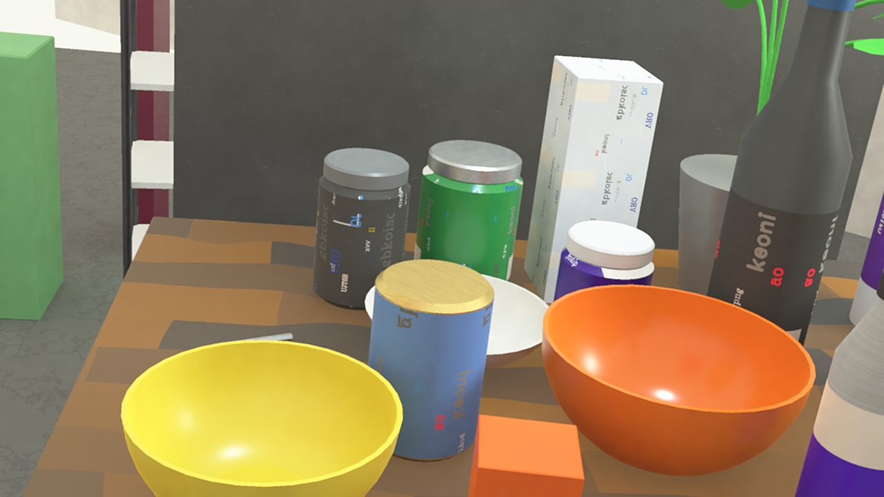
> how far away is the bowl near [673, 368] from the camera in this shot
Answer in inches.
29.8 inches
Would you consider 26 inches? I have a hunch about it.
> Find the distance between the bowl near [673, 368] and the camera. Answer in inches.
29.8 inches
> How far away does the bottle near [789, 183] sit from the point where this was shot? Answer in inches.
27.9 inches
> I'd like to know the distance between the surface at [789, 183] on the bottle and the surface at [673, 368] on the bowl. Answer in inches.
6.1 inches
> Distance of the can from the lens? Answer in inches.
24.5 inches
